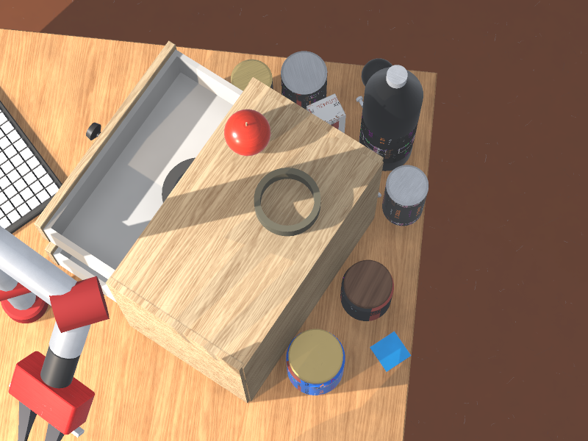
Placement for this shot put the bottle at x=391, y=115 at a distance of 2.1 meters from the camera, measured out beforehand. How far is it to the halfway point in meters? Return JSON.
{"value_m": 1.05}
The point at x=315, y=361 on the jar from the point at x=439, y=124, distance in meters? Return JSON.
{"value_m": 1.27}
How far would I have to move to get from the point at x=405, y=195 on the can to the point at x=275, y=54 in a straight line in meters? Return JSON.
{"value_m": 1.23}
